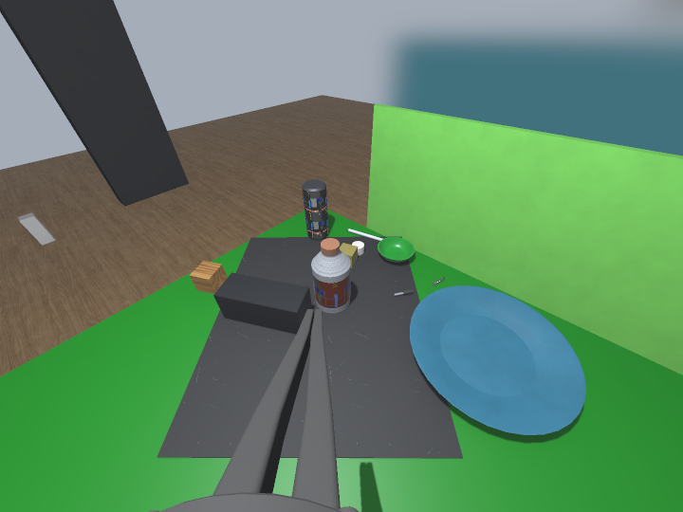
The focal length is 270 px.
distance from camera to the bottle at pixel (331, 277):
42.4 cm.
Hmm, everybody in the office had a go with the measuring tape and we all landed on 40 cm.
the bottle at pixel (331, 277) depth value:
40 cm.
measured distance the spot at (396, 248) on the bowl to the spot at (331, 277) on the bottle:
22.8 cm.
